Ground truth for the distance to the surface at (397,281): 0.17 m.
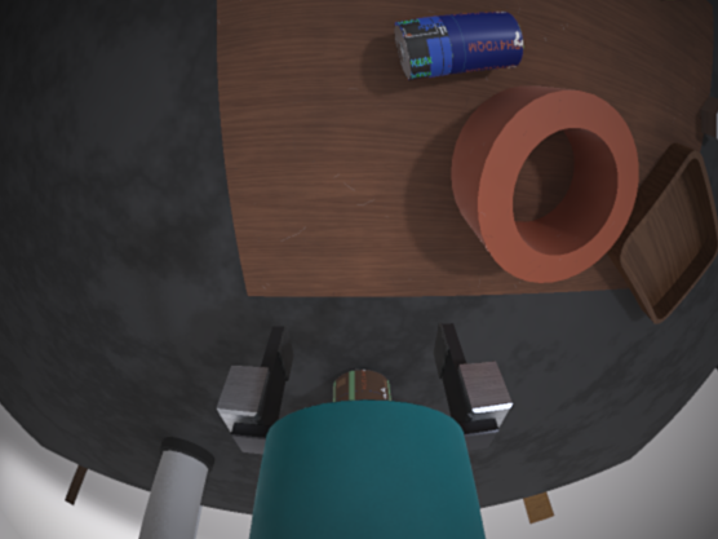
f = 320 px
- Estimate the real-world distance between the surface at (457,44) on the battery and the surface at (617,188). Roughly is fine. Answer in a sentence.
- It comes to 0.09 m.
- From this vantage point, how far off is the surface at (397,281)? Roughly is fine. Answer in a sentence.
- The camera is 0.17 m from the surface at (397,281).
